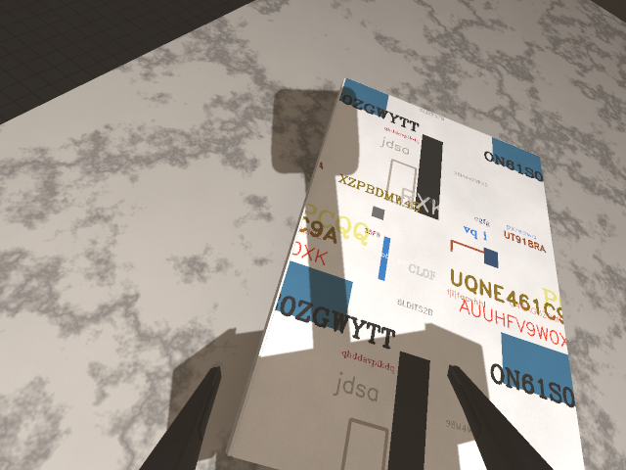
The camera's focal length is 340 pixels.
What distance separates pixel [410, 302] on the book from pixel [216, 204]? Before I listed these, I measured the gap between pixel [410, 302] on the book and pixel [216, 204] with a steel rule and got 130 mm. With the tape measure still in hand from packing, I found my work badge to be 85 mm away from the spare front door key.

130 mm

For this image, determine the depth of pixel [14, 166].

194 mm

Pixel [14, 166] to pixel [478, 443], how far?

263 mm

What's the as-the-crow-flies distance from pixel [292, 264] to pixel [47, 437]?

129 mm

